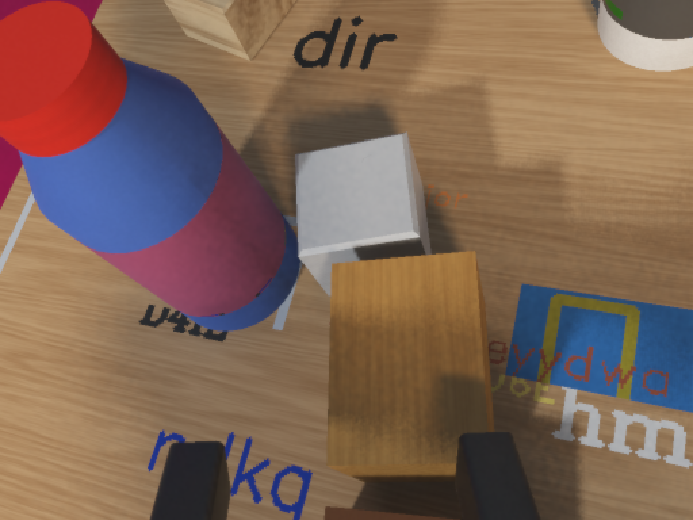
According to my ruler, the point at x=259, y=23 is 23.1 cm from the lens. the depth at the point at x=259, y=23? 23.1 cm
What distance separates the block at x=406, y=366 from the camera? 14.2 cm
